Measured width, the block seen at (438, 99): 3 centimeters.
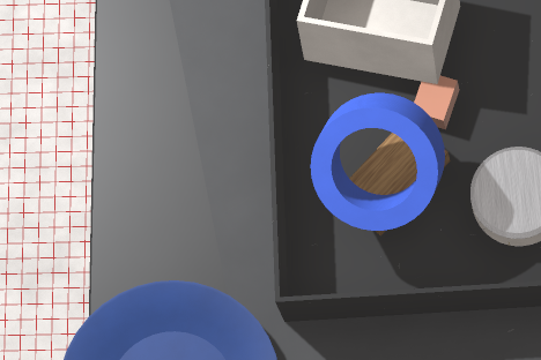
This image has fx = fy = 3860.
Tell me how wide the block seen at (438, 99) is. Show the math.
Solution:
Real size = 3.0 cm, as given
So the width is 3.0 cm.
